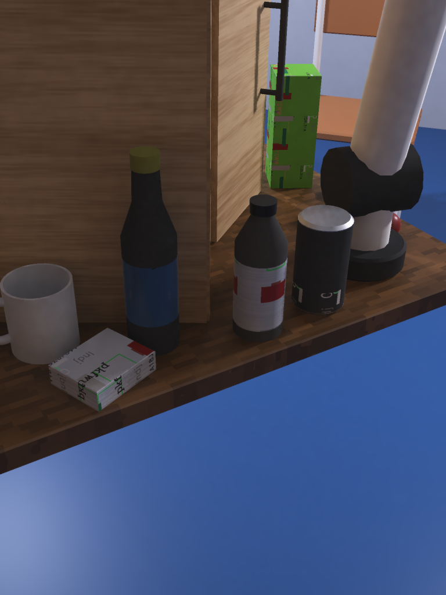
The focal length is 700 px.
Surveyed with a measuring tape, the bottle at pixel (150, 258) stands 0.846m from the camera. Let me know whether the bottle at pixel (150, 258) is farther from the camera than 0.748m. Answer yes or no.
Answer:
Yes.
